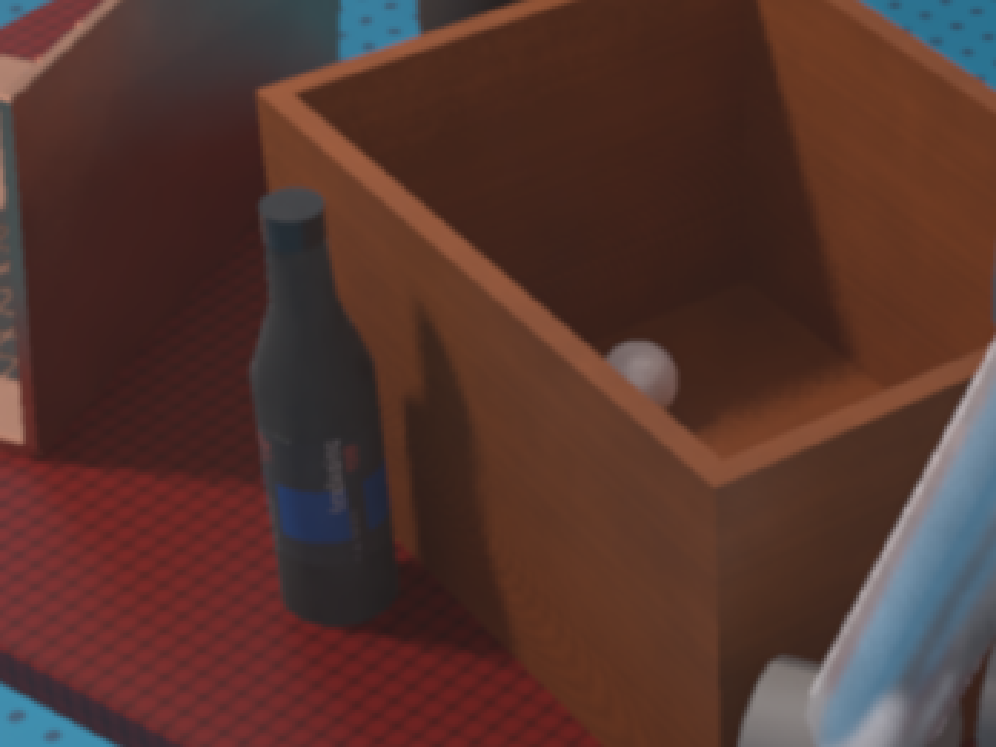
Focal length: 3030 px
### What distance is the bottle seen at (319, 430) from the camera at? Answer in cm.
145 centimetres

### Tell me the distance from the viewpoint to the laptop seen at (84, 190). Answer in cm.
158 centimetres

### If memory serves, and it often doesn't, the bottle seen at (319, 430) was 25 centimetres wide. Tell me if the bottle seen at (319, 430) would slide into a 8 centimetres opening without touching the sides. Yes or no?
Yes

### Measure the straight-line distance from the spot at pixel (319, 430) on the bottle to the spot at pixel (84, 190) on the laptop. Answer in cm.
24 centimetres

